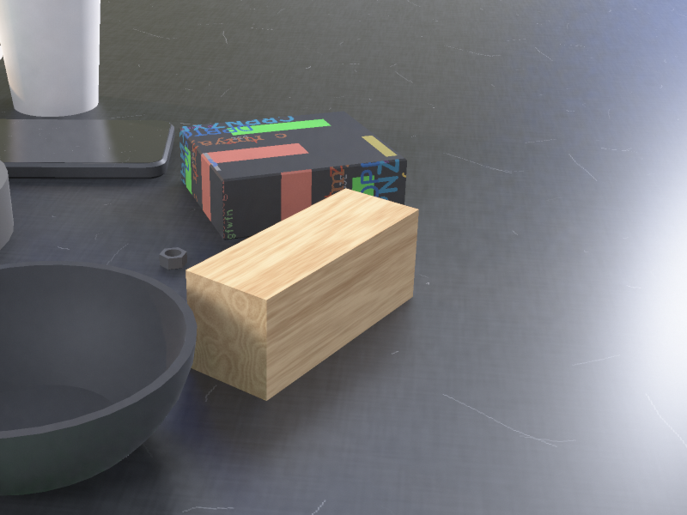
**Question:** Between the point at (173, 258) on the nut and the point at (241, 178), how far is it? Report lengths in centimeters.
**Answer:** 4.6 cm

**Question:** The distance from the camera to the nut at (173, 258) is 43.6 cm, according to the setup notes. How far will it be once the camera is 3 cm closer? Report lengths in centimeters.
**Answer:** 40.6 cm

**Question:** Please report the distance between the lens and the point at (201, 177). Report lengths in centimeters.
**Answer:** 48.8 cm

